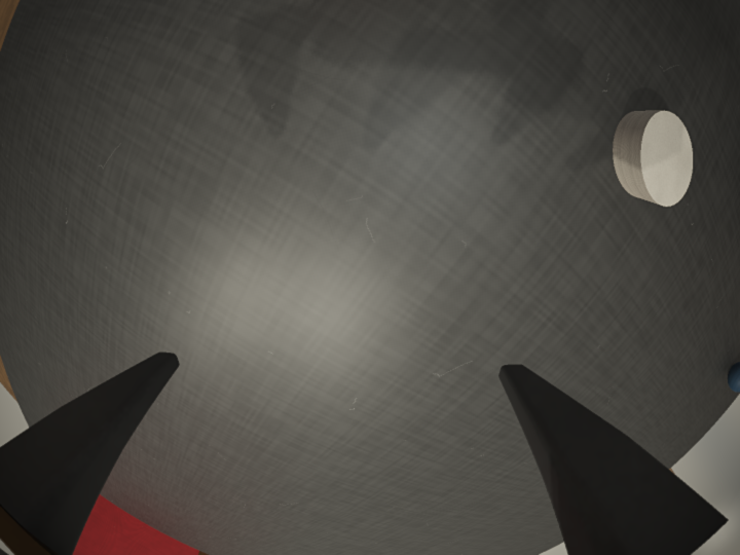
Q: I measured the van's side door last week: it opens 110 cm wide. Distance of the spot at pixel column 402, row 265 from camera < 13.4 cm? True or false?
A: false
